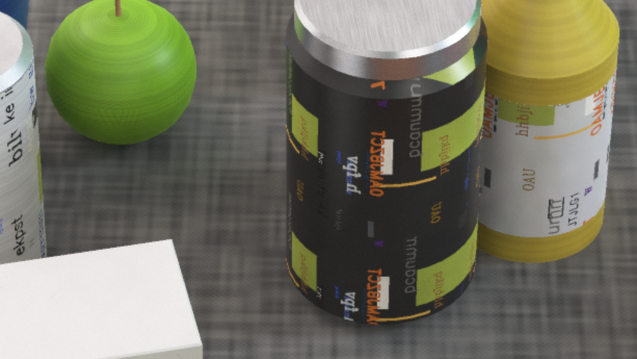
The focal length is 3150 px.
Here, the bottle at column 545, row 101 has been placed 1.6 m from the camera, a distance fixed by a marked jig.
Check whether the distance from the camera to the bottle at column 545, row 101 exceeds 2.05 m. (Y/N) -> N
